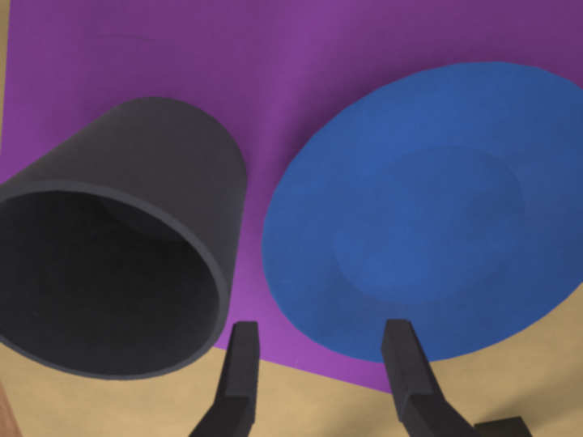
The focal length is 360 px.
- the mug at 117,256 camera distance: 185 millimeters
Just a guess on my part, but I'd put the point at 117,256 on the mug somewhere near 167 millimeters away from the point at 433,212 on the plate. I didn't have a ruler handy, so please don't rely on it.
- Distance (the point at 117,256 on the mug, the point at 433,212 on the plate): 173 millimeters
